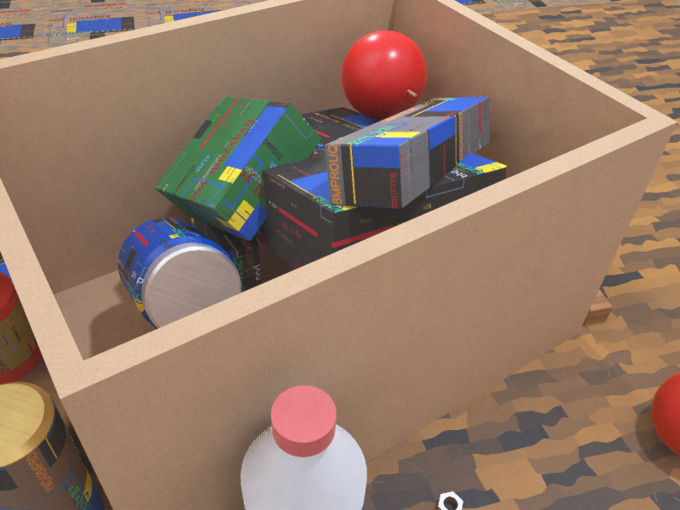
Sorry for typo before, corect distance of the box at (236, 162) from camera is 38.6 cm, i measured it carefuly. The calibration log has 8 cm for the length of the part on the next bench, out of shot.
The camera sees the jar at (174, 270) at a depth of 36.6 cm.
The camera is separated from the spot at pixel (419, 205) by 36 cm.
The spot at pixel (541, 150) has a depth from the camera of 43.9 cm.
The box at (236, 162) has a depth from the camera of 38.6 cm.
